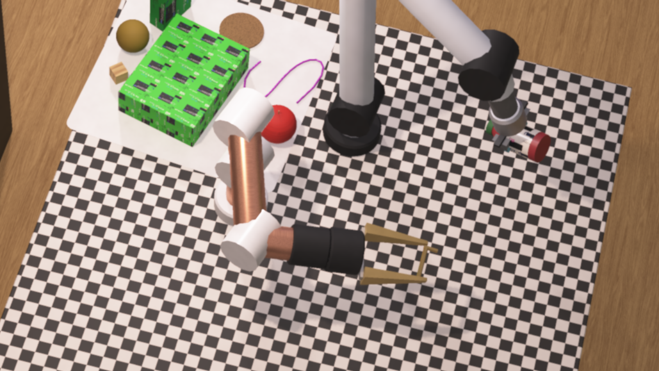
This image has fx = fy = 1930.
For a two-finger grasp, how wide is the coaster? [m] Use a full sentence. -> In reality, the coaster is 0.09 meters wide.
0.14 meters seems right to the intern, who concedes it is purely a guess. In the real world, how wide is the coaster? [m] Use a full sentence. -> The true width of the coaster is 0.09 meters.
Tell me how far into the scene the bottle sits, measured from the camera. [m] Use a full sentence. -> The bottle has a depth from the camera of 3.6 meters.
